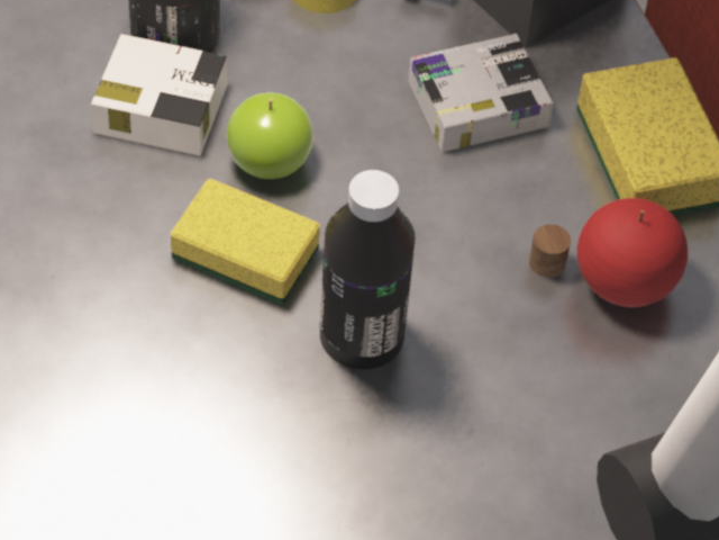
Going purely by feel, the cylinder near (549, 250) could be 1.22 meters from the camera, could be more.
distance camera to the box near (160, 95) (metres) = 1.46
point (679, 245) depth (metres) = 1.37
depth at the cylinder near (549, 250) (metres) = 1.4
